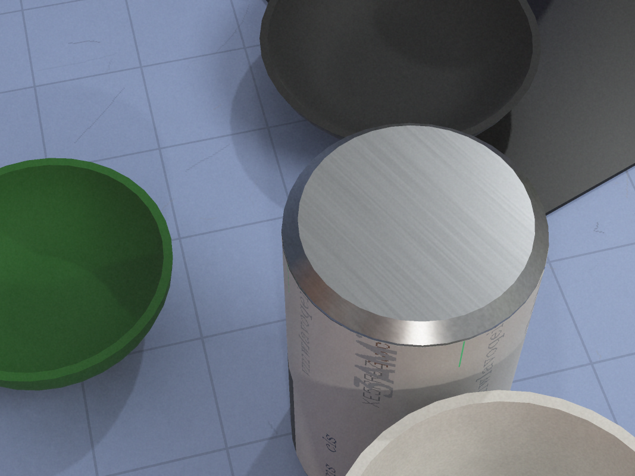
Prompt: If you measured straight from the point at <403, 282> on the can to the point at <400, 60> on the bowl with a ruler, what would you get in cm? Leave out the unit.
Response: 20.8

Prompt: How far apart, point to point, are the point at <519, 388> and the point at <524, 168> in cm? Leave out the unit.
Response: 9.1

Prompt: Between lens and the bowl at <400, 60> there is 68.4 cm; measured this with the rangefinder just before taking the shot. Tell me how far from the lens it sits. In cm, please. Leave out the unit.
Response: 68.4

